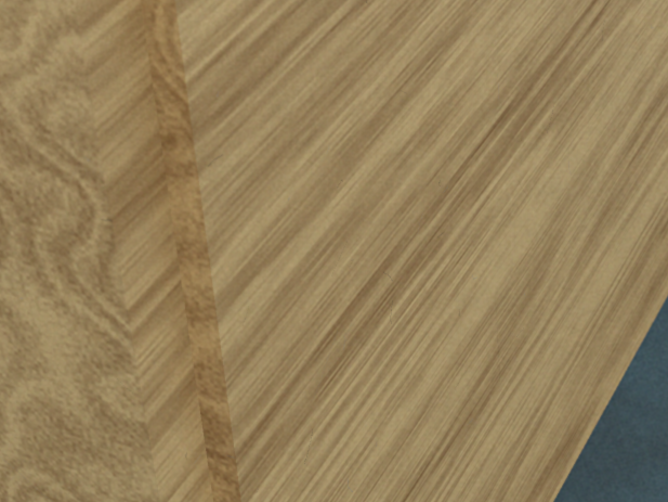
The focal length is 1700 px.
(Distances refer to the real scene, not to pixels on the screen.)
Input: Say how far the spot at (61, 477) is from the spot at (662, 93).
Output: They're about 6.2 in apart.
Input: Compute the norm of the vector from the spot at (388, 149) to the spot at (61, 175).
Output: Estimated: 2 in.
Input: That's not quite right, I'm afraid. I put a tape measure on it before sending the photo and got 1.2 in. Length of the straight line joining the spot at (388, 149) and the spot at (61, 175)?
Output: It comes to 1.2 in.
